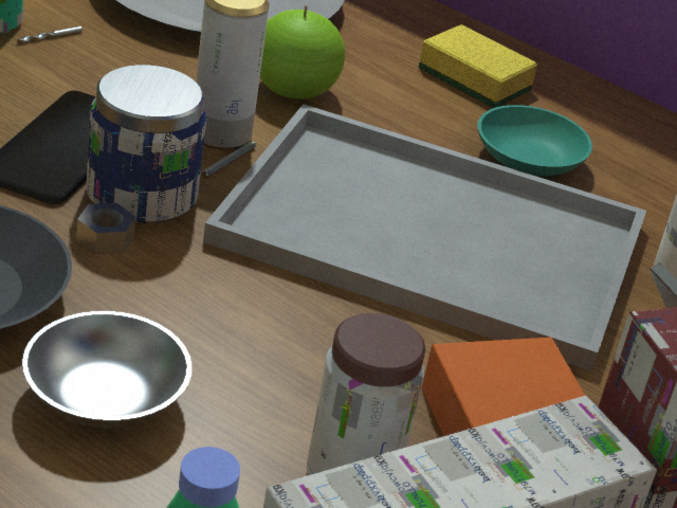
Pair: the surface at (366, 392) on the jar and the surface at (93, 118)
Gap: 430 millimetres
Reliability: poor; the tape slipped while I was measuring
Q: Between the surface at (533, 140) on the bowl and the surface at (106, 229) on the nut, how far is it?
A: around 435 millimetres
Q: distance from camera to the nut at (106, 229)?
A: around 1124 millimetres
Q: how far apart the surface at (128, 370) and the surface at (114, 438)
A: around 64 millimetres
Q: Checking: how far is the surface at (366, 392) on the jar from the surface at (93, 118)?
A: around 370 millimetres
